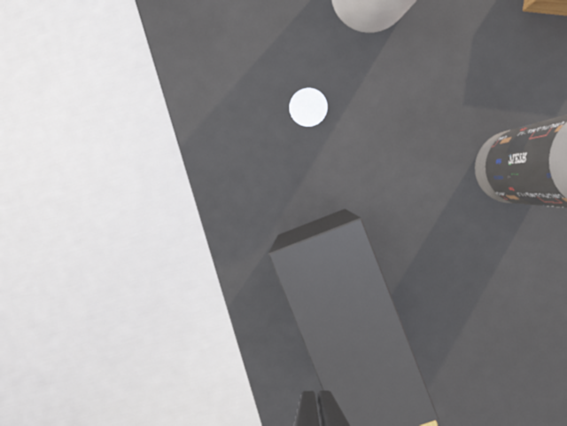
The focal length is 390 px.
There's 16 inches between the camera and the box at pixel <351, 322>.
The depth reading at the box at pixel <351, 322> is 16 inches.
